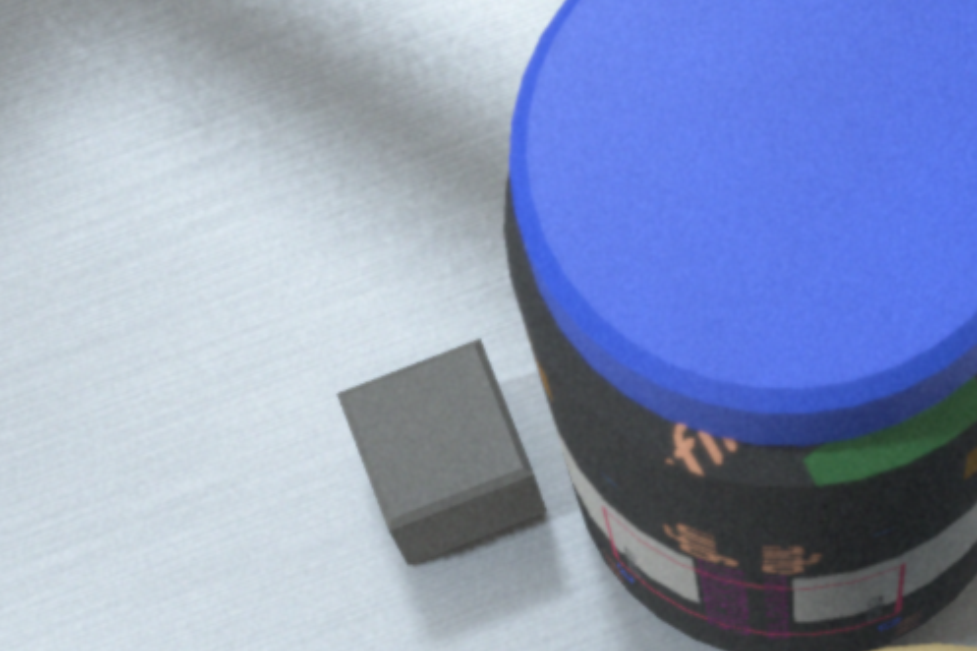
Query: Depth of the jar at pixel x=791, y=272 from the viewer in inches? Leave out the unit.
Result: 11.4
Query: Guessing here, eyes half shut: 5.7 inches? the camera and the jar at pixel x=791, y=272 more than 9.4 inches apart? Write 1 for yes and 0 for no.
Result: 1
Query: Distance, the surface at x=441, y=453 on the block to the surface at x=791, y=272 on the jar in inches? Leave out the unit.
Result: 4.1
